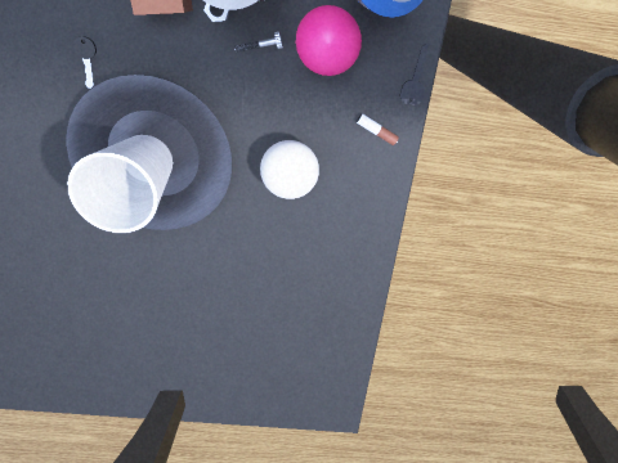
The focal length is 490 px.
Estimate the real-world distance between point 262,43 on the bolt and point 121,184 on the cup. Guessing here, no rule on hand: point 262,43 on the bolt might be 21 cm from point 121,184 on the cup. 19.2 cm
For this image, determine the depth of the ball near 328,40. 39.3 cm
